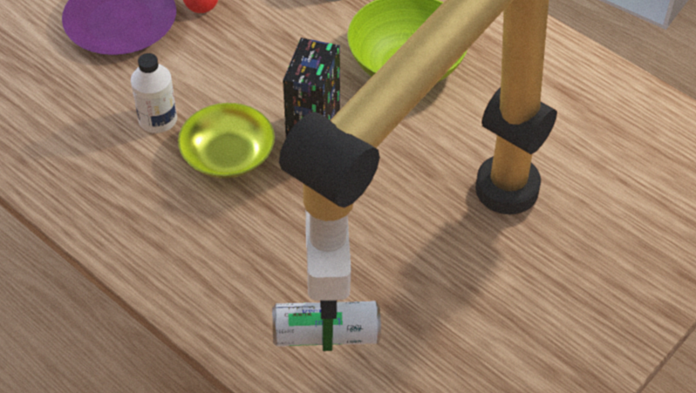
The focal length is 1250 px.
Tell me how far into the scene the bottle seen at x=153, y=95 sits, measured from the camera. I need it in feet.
6.2 ft

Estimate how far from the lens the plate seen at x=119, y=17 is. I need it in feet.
6.9 ft

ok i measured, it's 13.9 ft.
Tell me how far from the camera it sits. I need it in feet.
13.9 ft

